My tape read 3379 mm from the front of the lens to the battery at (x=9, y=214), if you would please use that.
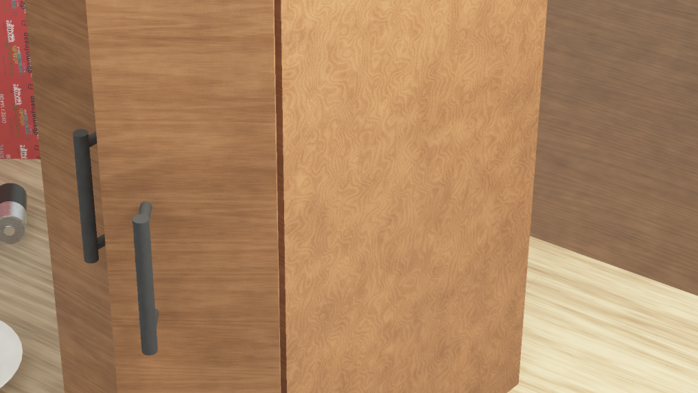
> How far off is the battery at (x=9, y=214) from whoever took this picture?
3379 mm
